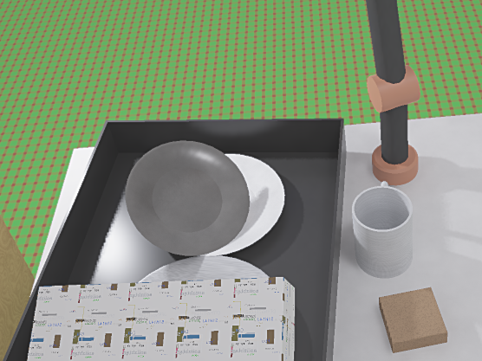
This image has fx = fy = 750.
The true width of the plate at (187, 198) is 185 mm.
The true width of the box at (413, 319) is 74 mm.
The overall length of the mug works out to 133 mm.
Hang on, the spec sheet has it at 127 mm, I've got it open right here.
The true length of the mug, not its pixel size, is 127 mm.
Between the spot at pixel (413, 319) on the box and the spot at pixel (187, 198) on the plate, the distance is 362 mm.
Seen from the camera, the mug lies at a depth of 950 mm.
